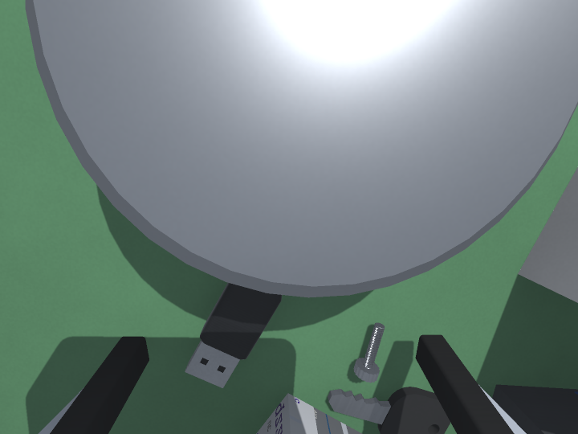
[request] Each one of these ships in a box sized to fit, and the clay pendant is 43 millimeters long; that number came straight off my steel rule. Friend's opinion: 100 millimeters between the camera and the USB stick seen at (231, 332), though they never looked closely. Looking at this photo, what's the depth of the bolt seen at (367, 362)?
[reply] 86 millimeters.
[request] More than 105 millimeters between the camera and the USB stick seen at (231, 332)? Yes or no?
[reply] No.
